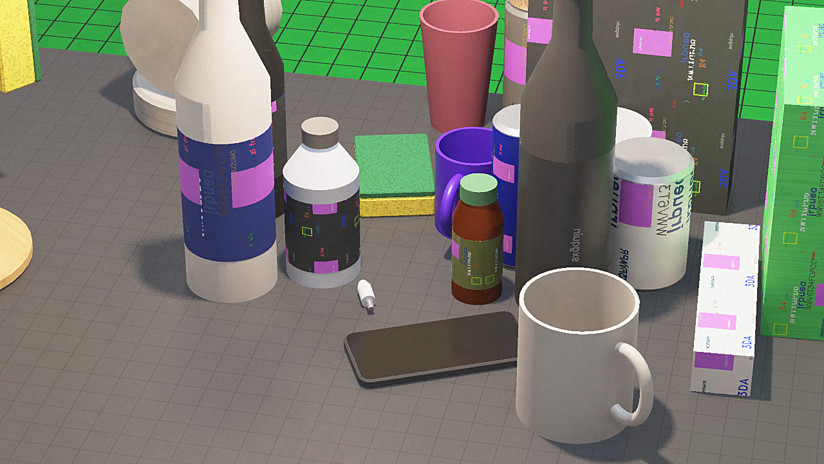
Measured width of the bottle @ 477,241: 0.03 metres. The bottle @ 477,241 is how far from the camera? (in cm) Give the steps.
True span = 3.0 cm, as given
Edge pixels: (452, 238), (503, 239)
Span in the image = √((503 − 452)² + (239 − 238)²) = 51 px
Focal length ≈ 2190 px
Depth = focal length × true span ÷ span in the image = 2190 × 3.0 ÷ 51 = 128.8 cm
